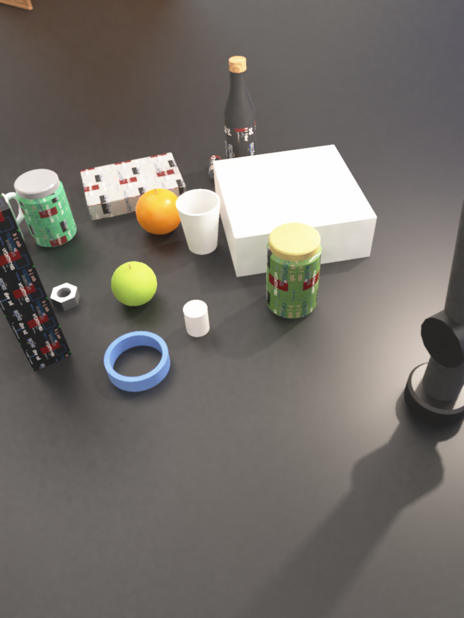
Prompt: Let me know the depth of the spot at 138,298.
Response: 83.9 cm.

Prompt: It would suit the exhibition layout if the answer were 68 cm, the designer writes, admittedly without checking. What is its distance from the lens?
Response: 83.9 cm.

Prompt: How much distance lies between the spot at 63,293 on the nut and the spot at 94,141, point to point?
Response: 50.2 cm.

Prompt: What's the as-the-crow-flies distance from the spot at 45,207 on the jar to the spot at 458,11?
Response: 148.3 cm.

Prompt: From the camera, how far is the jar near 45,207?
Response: 92.1 cm.

